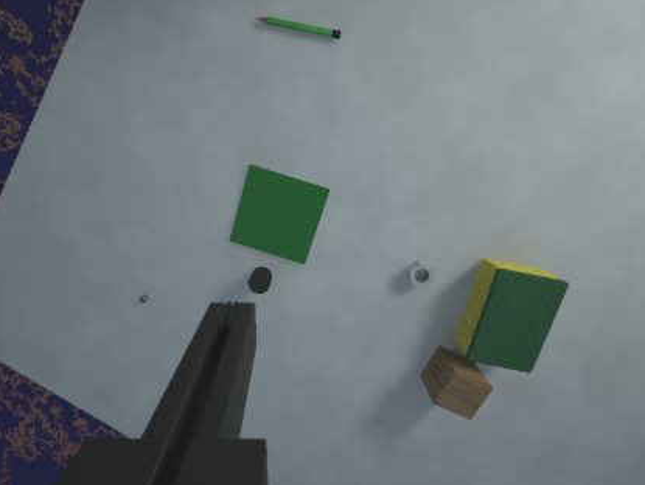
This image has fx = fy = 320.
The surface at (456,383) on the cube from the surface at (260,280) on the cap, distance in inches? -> about 9.7 inches
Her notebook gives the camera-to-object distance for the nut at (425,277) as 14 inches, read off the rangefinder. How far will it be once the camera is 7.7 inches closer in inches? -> 6.3 inches
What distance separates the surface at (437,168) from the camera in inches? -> about 12.9 inches
